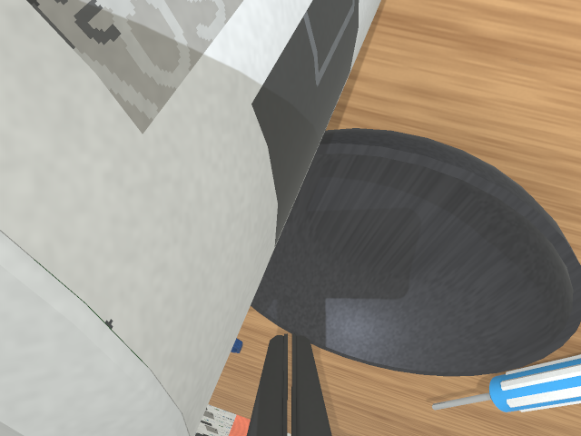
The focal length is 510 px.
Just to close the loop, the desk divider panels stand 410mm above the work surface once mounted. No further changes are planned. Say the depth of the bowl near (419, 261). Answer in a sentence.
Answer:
The depth of the bowl near (419, 261) is 178mm.
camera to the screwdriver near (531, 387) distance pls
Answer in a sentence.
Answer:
The camera is separated from the screwdriver near (531, 387) by 203mm.
